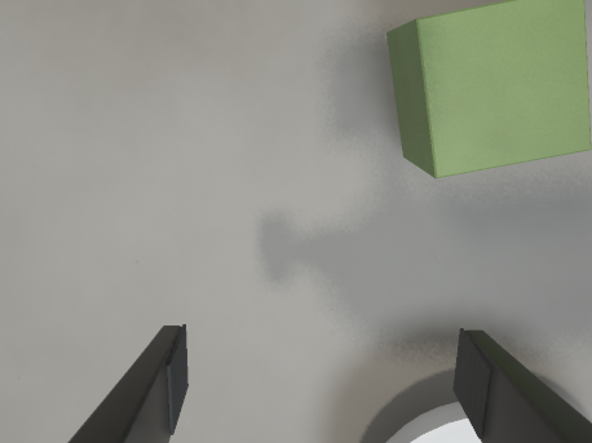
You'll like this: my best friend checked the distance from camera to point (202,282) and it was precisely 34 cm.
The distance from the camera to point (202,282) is 34 cm.
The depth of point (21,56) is 30 cm.
